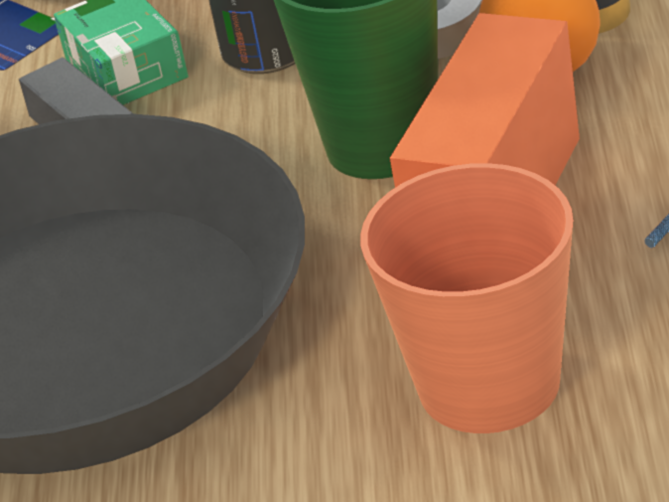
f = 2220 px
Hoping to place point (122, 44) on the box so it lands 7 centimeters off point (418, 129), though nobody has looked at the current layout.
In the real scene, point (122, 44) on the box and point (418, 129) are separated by 24 centimeters, point to point.
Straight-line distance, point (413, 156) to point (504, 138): 4 centimeters.
